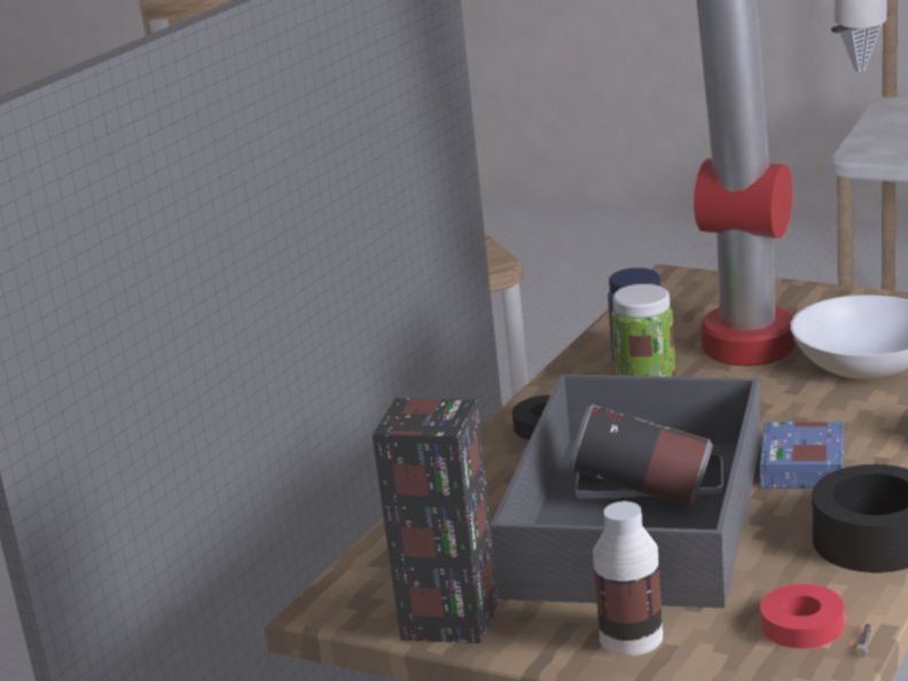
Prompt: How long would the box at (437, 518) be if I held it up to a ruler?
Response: 0.21 m

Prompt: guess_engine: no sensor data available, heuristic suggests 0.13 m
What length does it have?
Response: 0.21 m

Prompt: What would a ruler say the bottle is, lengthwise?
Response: 0.13 m

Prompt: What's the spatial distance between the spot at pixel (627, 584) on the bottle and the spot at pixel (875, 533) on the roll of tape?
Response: 0.24 m

